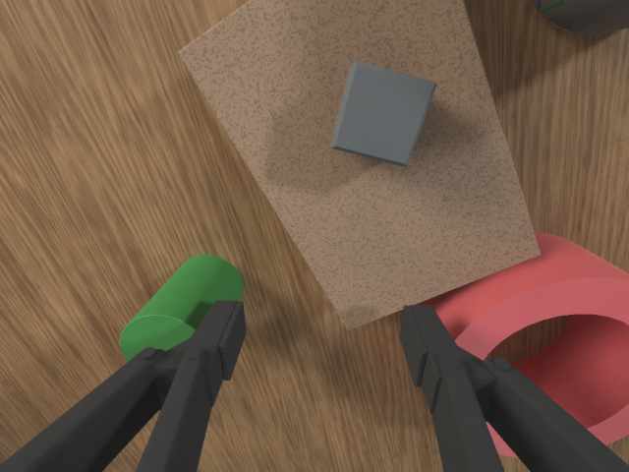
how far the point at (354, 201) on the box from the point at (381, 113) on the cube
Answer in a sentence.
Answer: Measured in 3D, the distance from the point at (354, 201) on the box to the point at (381, 113) on the cube is 43mm.
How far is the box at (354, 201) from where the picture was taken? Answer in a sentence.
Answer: Relative to the camera, the box at (354, 201) sits at a depth of 131mm.
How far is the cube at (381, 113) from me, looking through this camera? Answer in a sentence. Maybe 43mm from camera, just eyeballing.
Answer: In camera coordinates, the cube at (381, 113) has a depth of 94mm.
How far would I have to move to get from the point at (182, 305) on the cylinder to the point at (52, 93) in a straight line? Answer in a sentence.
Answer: The point at (182, 305) on the cylinder and the point at (52, 93) are 122mm apart.
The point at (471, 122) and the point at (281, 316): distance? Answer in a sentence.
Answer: As the crow flies, the point at (471, 122) to the point at (281, 316) is 146mm.
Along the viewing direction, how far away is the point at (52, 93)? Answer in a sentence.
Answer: The range from the camera to the point at (52, 93) is 151mm.
